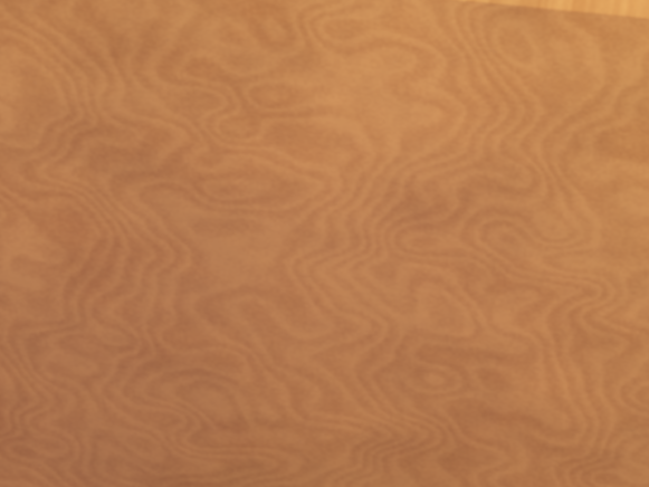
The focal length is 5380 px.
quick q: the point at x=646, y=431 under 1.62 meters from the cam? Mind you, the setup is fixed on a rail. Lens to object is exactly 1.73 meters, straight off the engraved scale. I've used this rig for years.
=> No.
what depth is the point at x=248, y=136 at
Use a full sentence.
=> Relative to the camera, the point at x=248, y=136 sits at a depth of 1.62 meters.
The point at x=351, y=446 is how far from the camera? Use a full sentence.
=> The point at x=351, y=446 has a depth from the camera of 1.77 meters.
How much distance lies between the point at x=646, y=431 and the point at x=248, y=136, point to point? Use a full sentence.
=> In the real scene, the point at x=646, y=431 and the point at x=248, y=136 are separated by 0.19 meters, point to point.
